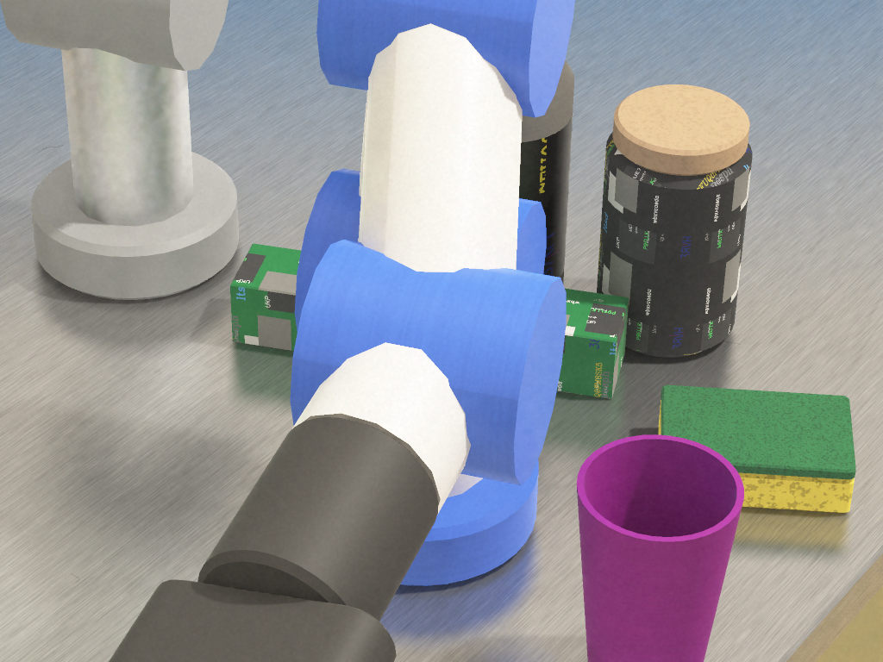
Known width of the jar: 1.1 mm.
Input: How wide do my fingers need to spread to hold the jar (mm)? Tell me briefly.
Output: Roughly 73 mm. The 1.1 mm figure must have the wrong number or unit.
